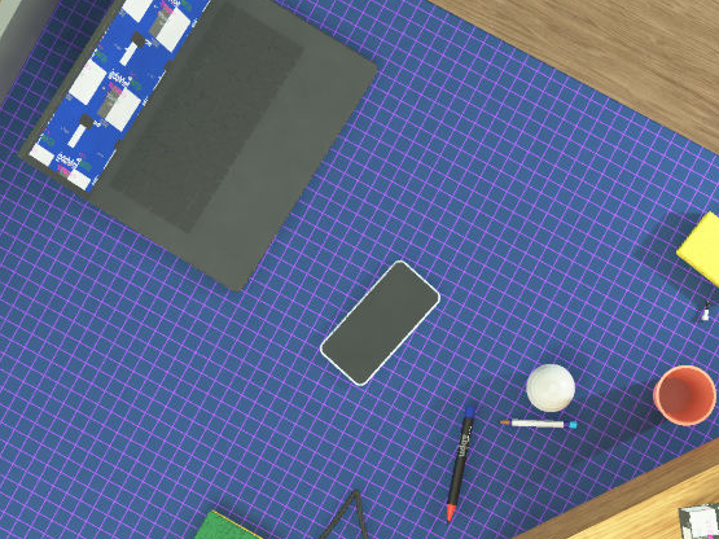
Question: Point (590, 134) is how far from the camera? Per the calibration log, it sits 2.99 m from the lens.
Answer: 2.99 m

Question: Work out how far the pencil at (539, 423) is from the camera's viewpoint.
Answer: 2.96 m

